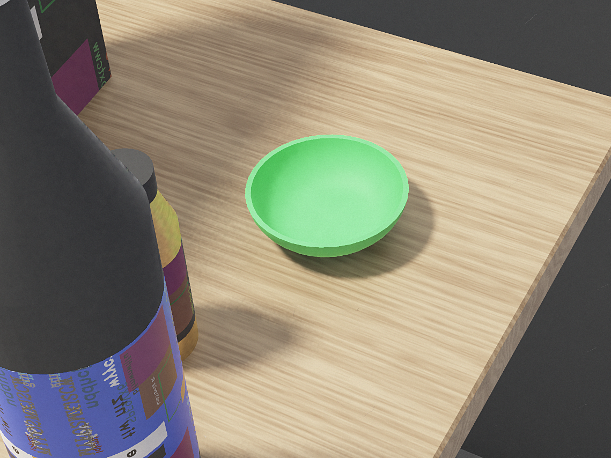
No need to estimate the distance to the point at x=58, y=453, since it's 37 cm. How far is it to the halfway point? 18.5 cm.
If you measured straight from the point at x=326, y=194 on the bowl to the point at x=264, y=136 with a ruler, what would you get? 5.3 cm.
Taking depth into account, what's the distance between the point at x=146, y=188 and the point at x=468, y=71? 23.1 cm.
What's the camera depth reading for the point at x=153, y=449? 38.4 cm.
